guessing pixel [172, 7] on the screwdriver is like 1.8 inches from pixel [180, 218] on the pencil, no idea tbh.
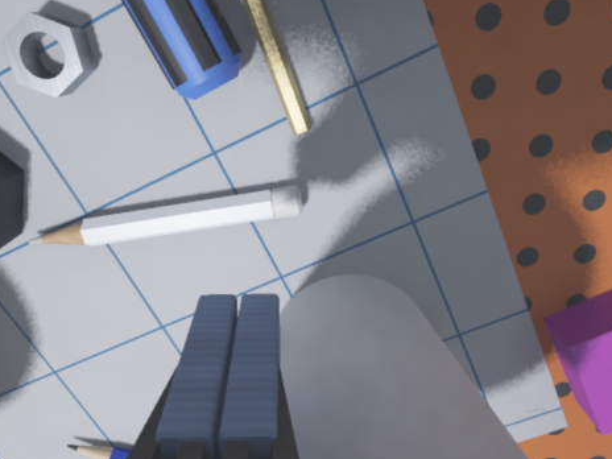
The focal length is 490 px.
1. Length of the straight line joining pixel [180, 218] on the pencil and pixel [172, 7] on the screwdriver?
about 2.4 inches
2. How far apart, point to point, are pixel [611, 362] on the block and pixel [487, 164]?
about 3 inches
